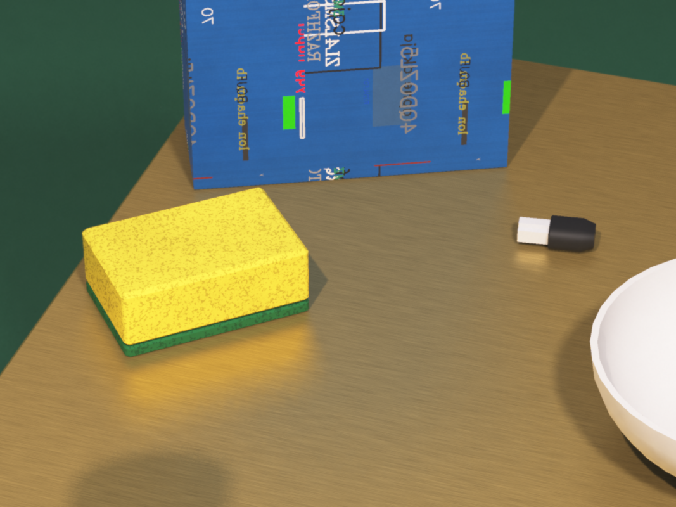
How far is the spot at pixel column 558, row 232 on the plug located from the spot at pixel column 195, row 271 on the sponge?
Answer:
18.3 cm
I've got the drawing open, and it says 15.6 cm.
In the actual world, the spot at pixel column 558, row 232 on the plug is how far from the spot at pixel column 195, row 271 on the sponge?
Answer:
15.6 cm
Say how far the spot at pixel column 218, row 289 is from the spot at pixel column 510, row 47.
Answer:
17.1 cm
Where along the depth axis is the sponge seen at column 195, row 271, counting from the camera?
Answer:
93.1 cm
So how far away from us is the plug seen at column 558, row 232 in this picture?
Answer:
98.8 cm
